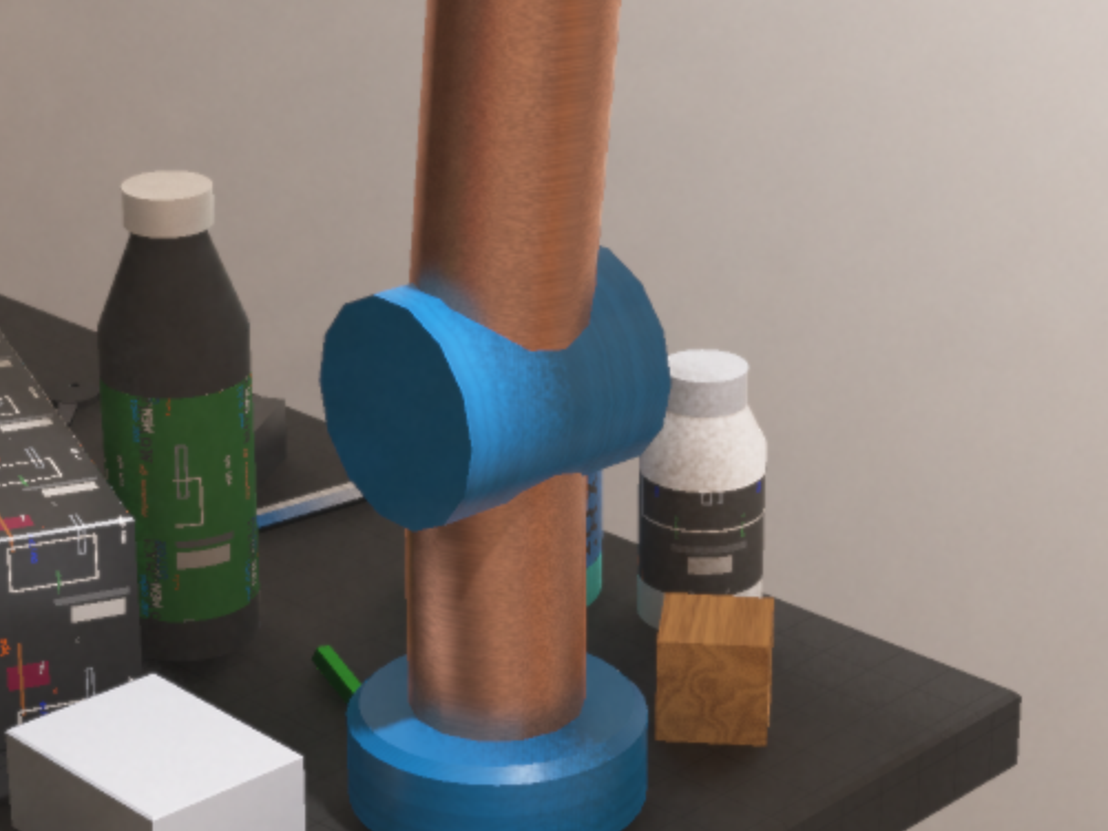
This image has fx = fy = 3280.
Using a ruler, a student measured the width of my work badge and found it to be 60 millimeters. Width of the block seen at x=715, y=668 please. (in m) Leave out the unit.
0.036
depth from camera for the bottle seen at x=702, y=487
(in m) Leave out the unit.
1.117
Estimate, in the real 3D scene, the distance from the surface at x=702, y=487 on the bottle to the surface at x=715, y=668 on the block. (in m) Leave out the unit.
0.082
